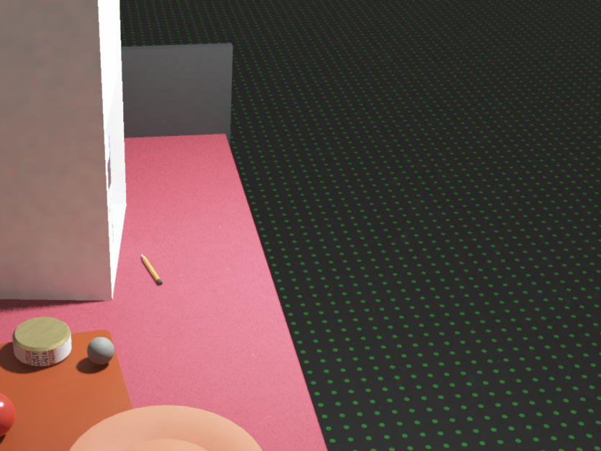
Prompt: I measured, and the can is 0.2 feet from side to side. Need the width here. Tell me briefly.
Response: 0.2 feet wide.

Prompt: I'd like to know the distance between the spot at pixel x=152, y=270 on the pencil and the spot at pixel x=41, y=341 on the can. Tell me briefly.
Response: Straight line: 0.7 feet.

